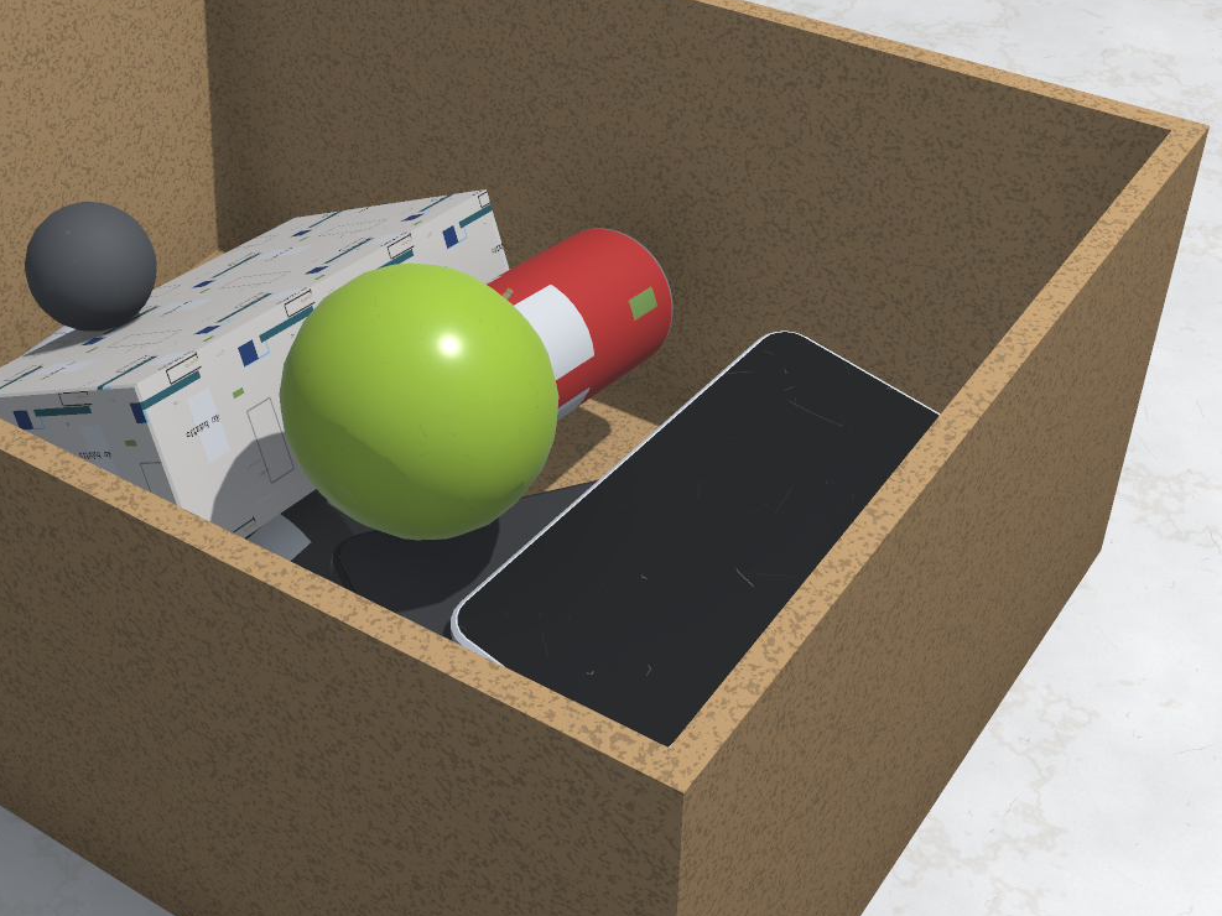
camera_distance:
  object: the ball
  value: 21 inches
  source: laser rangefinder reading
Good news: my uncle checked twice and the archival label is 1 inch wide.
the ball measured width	1.5 inches
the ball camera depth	21 inches
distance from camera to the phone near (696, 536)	19.1 inches
